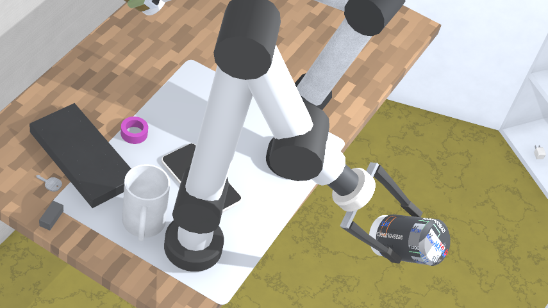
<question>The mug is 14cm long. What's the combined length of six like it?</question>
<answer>It works out to 84cm.</answer>
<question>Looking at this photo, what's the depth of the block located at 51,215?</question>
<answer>That's 188cm.</answer>
